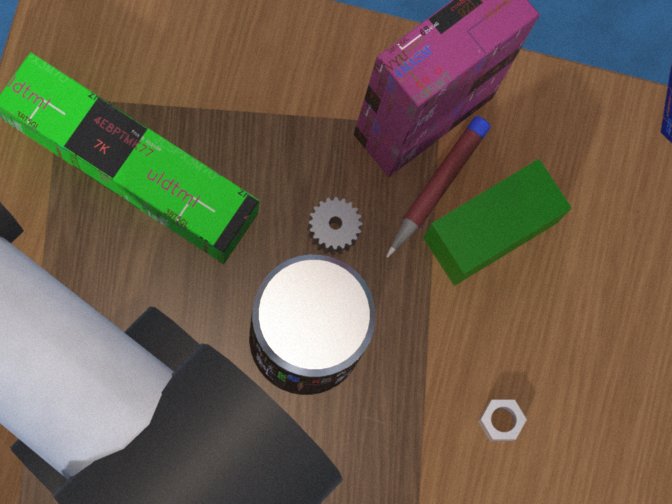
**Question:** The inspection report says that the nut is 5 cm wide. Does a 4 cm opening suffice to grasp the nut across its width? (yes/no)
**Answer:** no

